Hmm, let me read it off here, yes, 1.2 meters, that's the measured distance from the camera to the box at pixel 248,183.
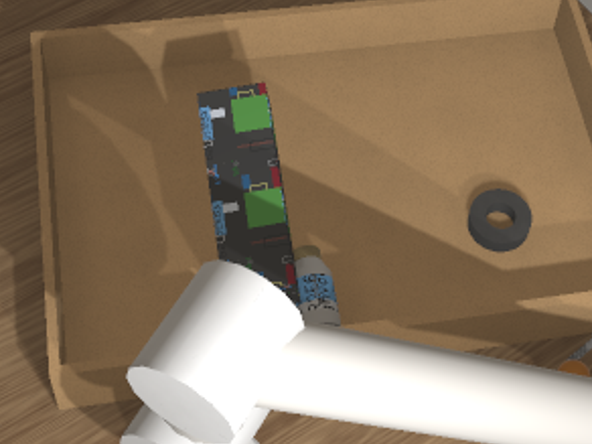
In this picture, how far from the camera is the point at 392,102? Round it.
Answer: Relative to the camera, the point at 392,102 sits at a depth of 1.4 meters.
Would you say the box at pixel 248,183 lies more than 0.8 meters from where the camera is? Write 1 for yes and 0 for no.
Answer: 1
